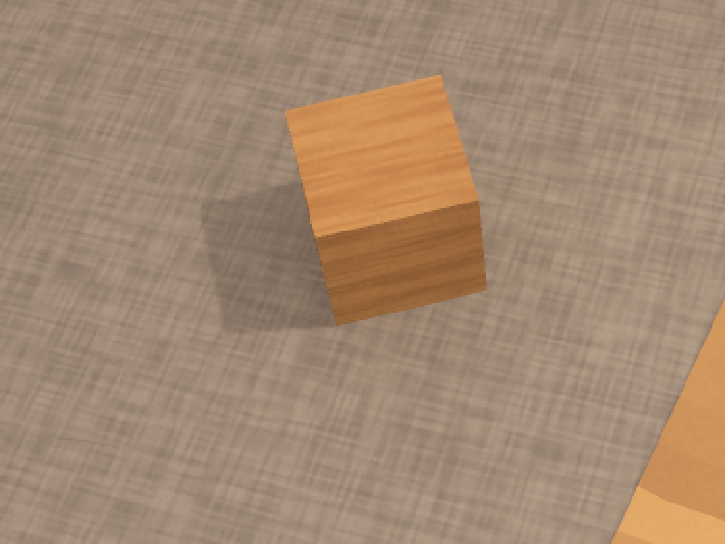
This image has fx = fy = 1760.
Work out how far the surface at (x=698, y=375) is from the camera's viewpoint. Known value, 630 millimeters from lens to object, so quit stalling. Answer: 630 millimeters.
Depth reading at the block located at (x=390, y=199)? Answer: About 618 millimeters.
